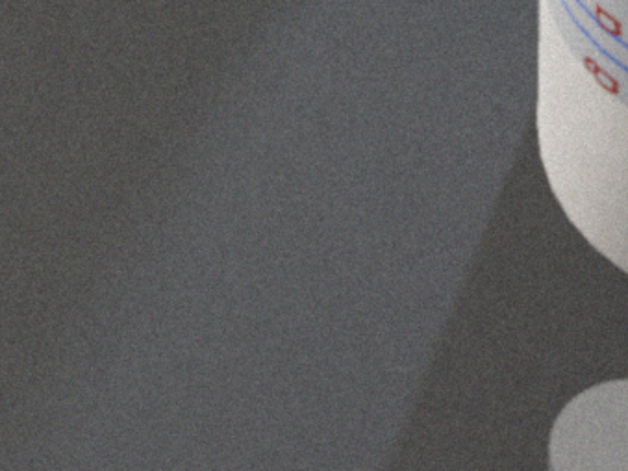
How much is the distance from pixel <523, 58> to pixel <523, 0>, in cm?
about 1.2 centimeters
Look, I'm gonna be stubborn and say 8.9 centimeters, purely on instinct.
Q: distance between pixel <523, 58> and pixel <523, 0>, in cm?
about 1.2 centimeters
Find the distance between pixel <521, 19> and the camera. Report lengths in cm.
about 54 centimeters
